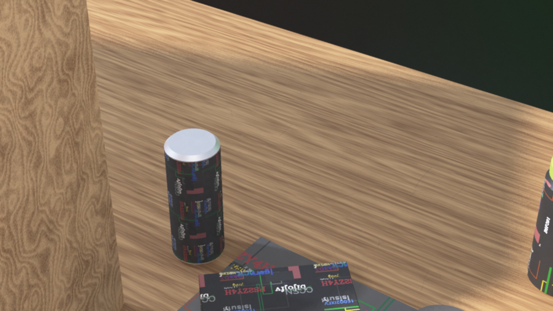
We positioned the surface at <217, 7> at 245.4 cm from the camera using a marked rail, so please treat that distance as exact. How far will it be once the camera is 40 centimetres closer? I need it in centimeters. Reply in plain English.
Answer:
Going by the figure you gave, it's 205.4 centimetres.
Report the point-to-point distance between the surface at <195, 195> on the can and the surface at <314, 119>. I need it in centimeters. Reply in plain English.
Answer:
It comes to 25.3 centimetres.
